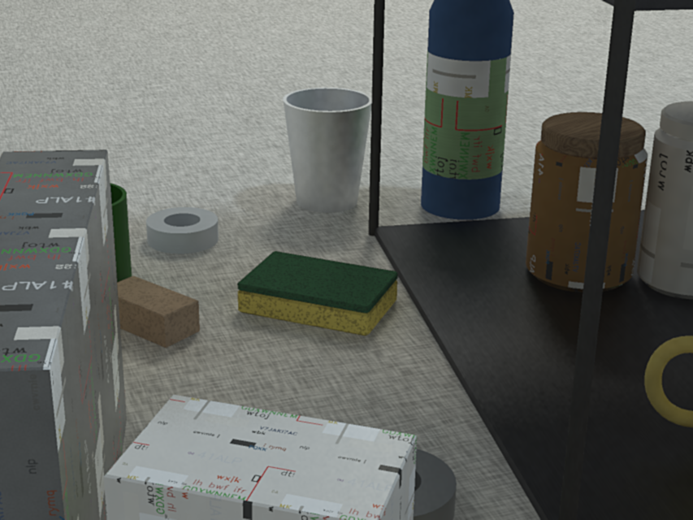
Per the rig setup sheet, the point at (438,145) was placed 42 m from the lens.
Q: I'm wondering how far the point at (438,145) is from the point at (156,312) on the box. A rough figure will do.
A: approx. 14 in
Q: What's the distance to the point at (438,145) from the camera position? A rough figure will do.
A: I think there's been a mix-up: it looks like 42 in, not 42 m.
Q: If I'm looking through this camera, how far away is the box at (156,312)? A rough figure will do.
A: approx. 33 in
